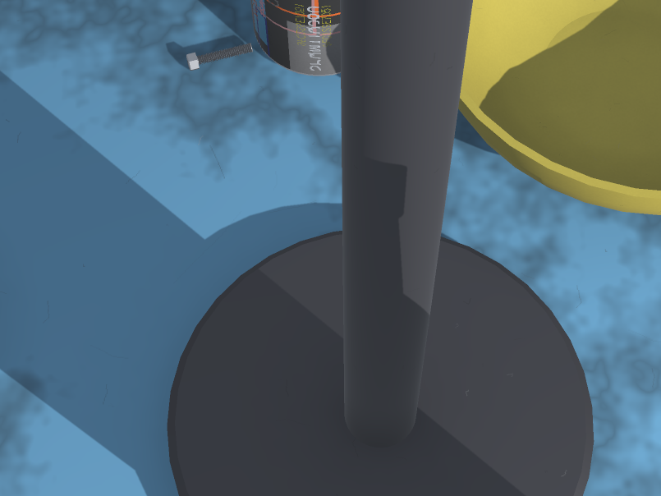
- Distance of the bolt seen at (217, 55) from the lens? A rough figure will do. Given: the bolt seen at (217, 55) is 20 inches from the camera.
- 20 inches
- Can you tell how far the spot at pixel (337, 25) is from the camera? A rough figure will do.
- 19 inches
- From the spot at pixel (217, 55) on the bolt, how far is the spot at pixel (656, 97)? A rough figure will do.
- 7 inches
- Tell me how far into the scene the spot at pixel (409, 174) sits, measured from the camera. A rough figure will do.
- 11 inches
